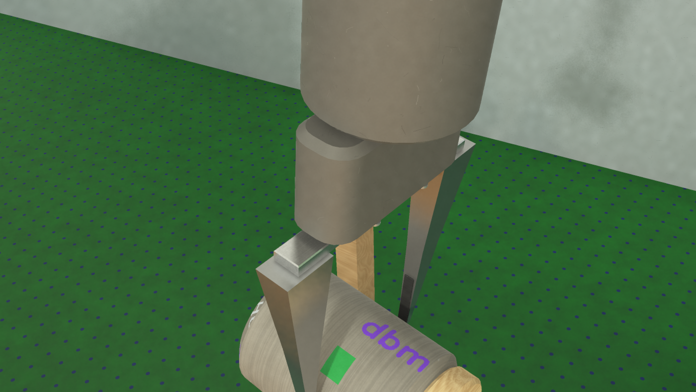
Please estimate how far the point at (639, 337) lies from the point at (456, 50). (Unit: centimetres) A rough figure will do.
about 173 cm
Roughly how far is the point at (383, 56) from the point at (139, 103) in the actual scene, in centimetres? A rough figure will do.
about 272 cm
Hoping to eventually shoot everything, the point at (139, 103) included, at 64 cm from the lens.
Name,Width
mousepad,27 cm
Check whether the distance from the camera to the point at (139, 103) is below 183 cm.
no
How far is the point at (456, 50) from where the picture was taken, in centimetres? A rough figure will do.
about 25 cm
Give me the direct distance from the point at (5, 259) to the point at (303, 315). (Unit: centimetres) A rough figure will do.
about 205 cm
